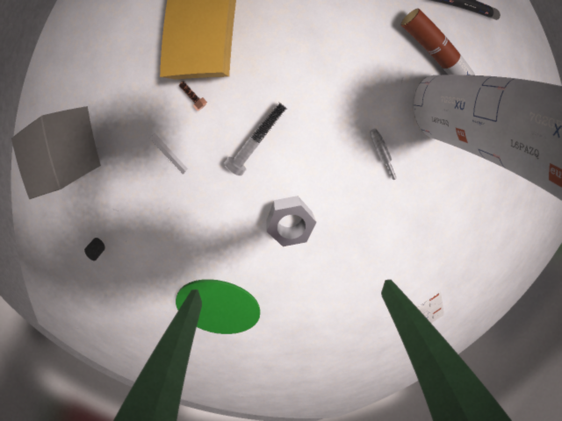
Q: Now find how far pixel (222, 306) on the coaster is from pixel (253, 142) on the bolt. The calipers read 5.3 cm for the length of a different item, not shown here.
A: 17.1 cm
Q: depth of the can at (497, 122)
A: 6.8 cm
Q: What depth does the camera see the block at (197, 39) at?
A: 9.5 cm
